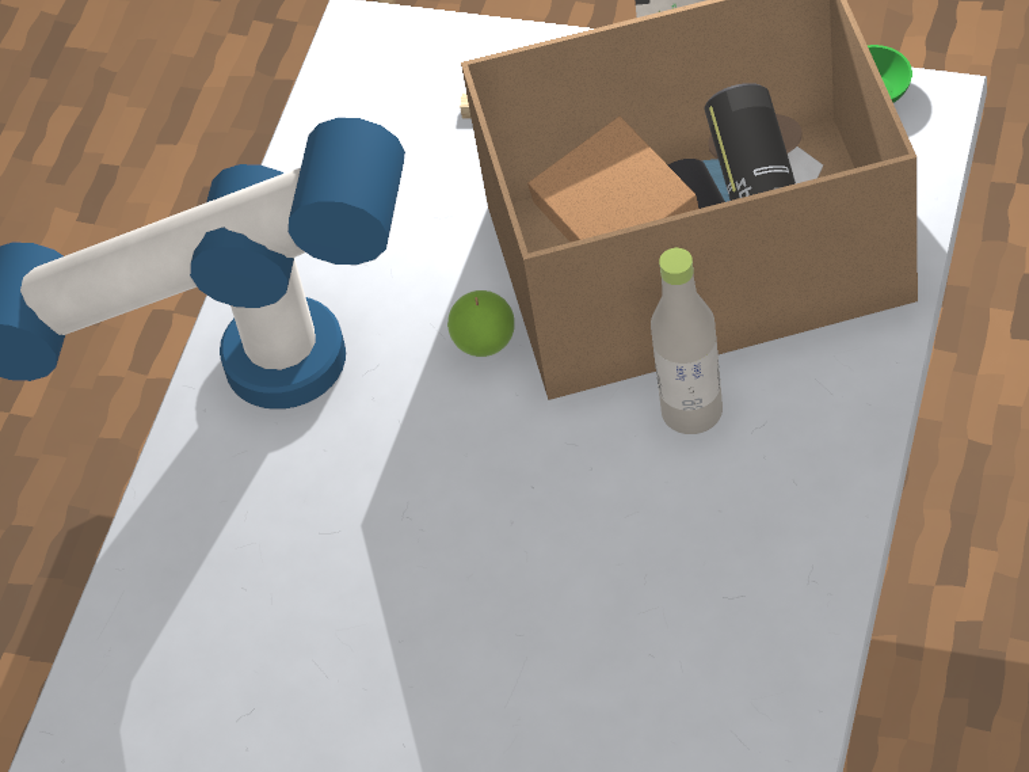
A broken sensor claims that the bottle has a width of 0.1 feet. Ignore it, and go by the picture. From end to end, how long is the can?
about 0.4 feet
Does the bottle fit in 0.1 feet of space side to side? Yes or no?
no
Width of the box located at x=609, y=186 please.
about 0.4 feet
